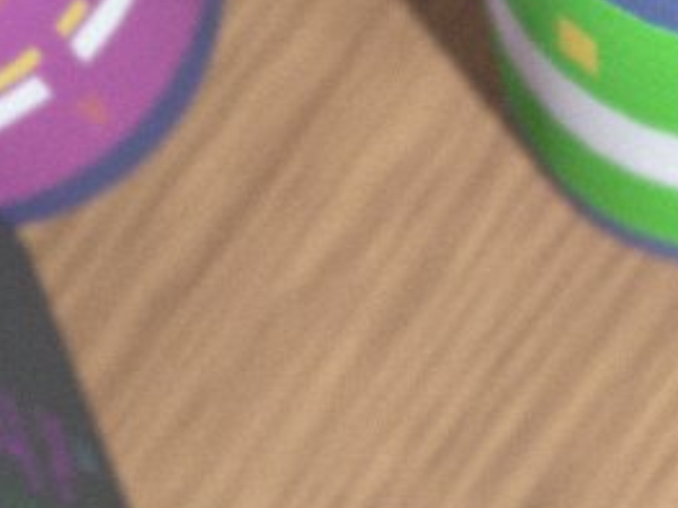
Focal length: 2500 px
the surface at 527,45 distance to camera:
0.24 m
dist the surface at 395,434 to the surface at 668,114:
0.09 m
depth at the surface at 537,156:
0.3 m
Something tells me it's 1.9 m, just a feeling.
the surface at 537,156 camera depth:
0.3 m
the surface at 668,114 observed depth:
0.23 m
